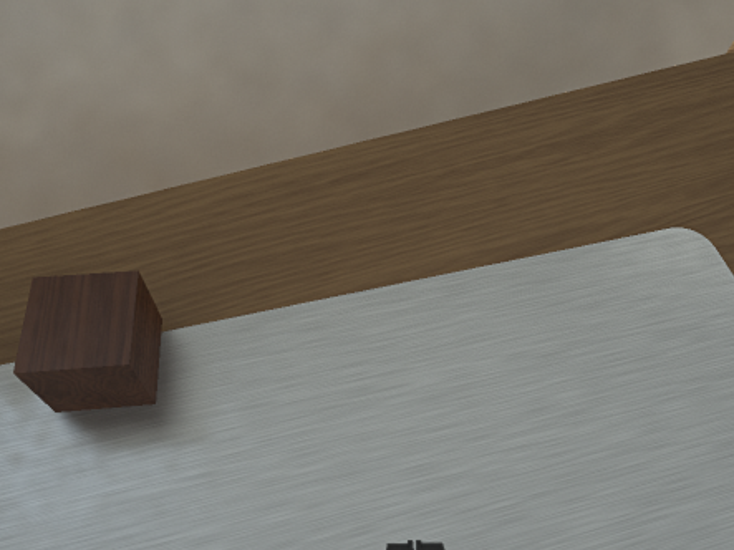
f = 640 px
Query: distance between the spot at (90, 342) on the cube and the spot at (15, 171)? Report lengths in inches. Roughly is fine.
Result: 15in
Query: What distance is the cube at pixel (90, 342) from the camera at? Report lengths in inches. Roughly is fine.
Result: 9in
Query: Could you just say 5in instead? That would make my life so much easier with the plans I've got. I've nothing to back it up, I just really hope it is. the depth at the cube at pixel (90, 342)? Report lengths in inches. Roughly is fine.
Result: 9in
